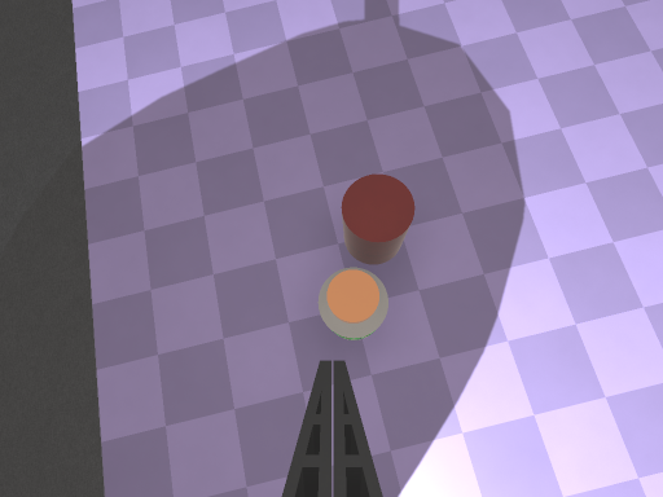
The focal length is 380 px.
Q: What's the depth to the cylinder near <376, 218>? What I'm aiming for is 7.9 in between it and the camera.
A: approx. 10 in
